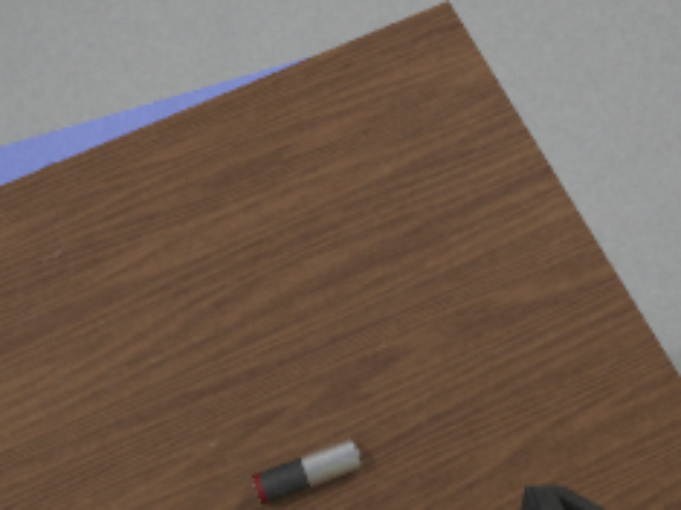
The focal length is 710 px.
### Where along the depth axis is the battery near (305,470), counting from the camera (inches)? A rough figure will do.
Roughly 13 inches from the viewpoint.

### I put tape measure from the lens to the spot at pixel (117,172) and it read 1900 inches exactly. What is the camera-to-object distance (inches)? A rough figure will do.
I think there's been a mix-up: it looks like 15 inches, not 1900 inches.

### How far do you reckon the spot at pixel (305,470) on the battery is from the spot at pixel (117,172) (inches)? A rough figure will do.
Around 8 inches, point to point.

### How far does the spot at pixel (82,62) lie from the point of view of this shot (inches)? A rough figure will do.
I'd say 57 inches.

